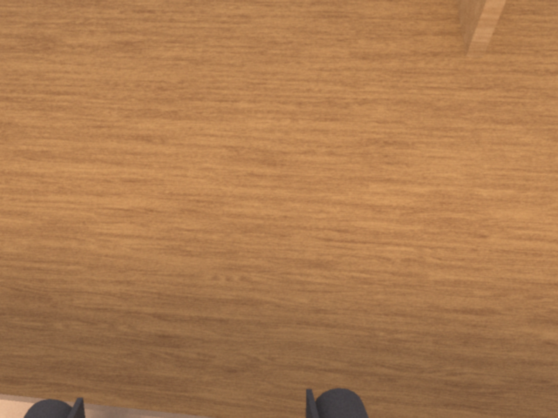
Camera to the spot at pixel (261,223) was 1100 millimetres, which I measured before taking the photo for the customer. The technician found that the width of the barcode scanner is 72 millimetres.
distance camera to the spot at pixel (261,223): 1100 millimetres.
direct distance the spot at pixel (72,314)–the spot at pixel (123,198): 286 millimetres.
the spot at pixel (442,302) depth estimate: 995 millimetres.
